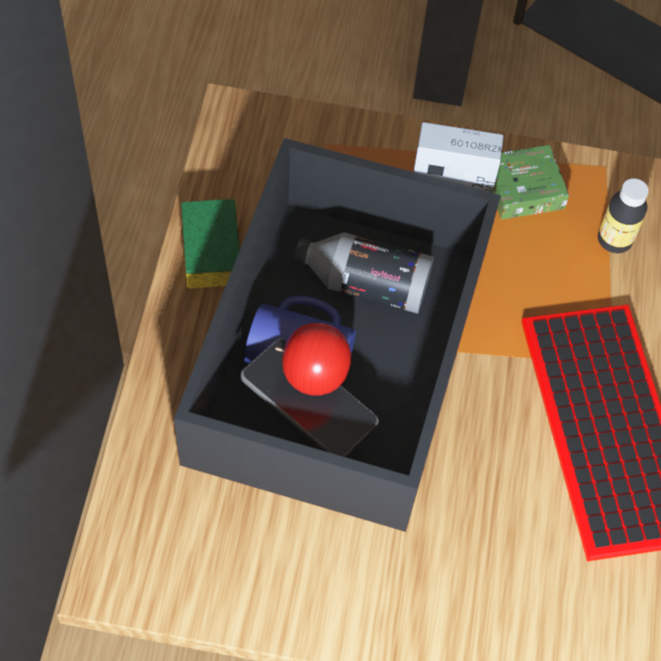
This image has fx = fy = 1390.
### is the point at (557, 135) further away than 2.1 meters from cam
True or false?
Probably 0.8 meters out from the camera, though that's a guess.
true

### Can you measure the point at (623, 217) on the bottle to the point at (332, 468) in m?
The distance is about 0.5 meters.

